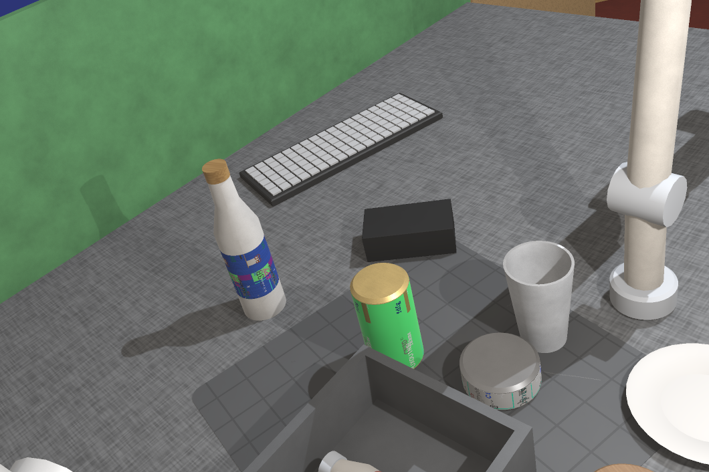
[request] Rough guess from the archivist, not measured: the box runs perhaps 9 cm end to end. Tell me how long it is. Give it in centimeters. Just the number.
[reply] 13
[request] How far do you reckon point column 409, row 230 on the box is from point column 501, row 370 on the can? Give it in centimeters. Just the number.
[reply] 26
